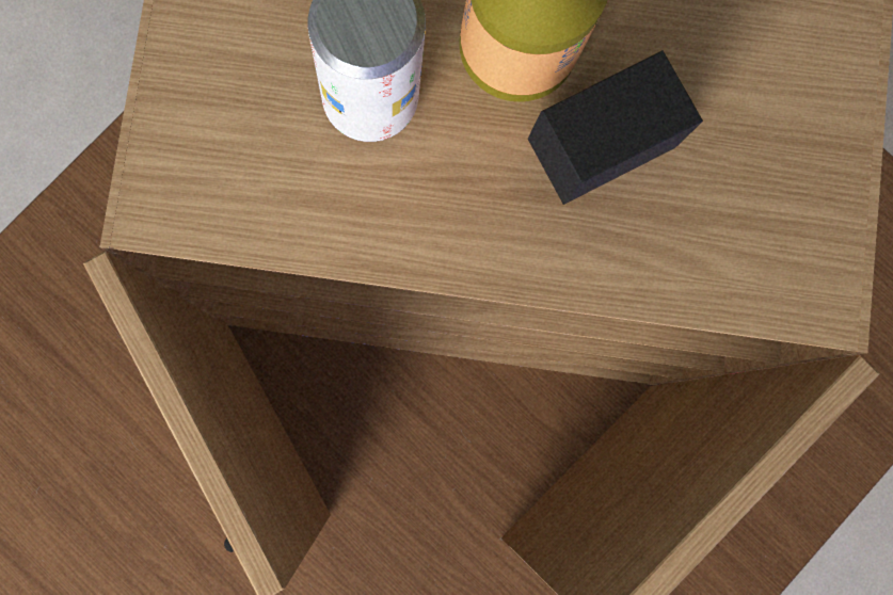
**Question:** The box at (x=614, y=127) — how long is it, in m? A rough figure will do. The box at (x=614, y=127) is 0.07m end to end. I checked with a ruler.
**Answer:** 0.07m

